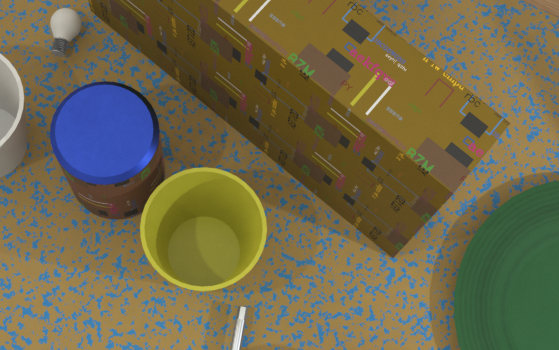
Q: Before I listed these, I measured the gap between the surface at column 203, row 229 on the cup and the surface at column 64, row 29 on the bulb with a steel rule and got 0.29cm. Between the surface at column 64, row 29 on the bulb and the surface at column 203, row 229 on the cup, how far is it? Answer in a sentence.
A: I think there's been a mix-up: it looks like 19.3cm, not 0.29cm.
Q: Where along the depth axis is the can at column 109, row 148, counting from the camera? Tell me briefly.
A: About 67.1cm.
